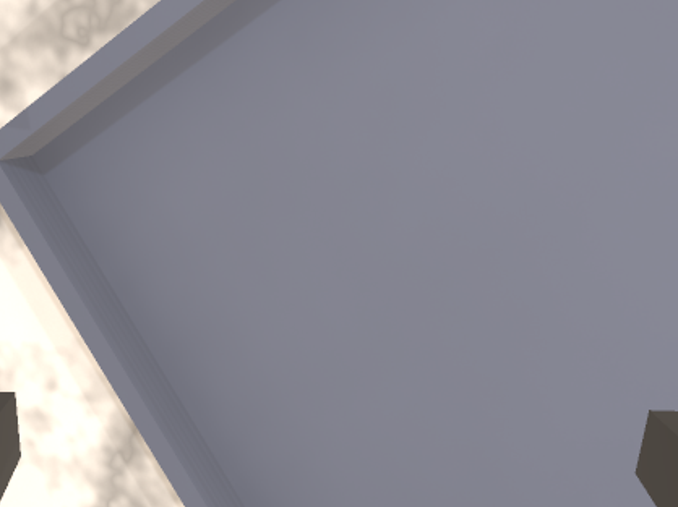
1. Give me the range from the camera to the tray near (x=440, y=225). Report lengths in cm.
21.8
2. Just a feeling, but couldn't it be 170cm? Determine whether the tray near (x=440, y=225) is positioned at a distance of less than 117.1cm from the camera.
yes
